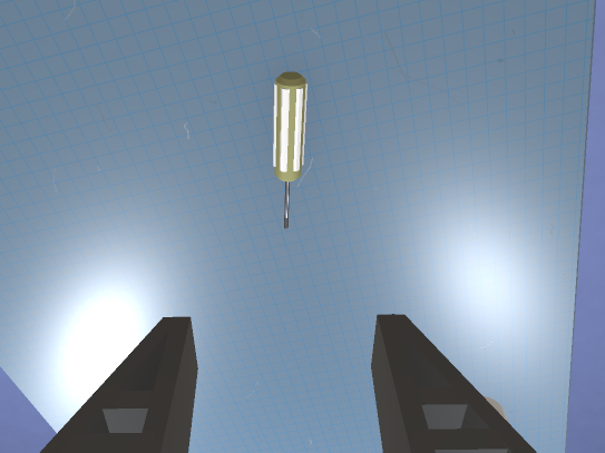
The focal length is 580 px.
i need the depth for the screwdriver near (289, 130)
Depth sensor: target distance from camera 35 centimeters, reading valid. 35 centimeters
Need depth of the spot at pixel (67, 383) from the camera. 51.4 centimeters
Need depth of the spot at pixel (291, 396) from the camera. 53.5 centimeters
